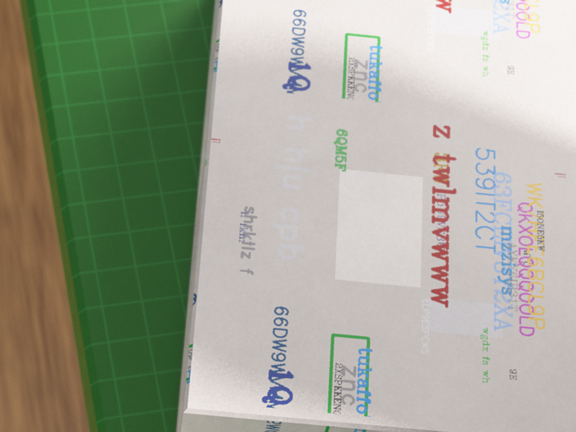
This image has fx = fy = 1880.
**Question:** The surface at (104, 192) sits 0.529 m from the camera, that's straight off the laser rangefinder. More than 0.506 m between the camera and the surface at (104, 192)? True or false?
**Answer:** true

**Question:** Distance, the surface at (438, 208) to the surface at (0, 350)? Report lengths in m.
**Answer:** I get 1.172 m.

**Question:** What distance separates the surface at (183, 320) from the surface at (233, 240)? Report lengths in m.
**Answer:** 0.074 m

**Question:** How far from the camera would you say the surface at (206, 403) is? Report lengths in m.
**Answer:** 0.421 m from the camera.

